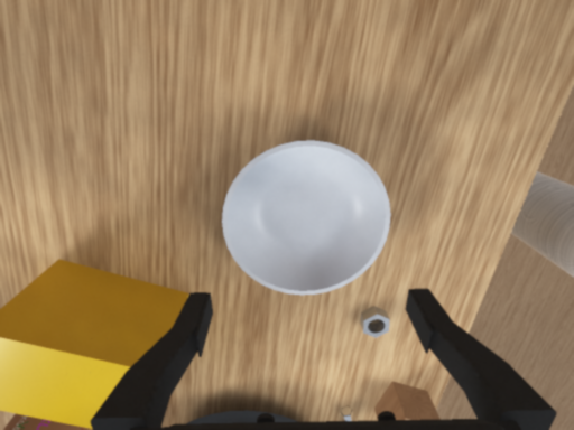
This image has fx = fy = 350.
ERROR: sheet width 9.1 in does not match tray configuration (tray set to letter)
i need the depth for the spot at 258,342 10.9 in.
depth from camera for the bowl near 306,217 9.1 in.
